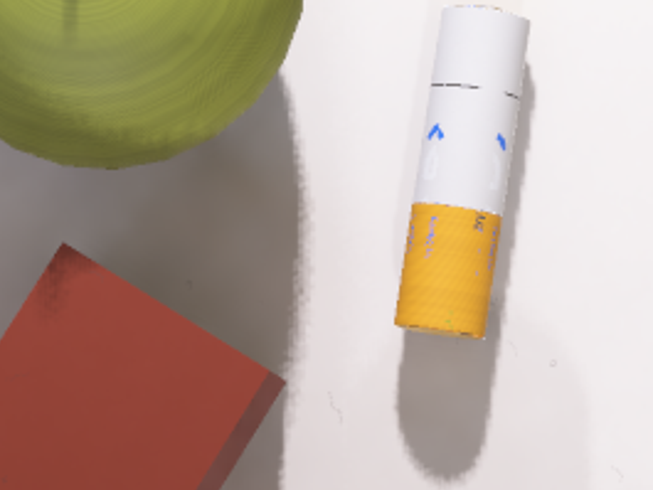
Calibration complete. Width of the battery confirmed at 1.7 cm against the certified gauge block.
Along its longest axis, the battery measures 6.5 cm.
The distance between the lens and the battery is 61.8 cm.
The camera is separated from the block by 58.2 cm.
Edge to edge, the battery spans 1.7 cm.
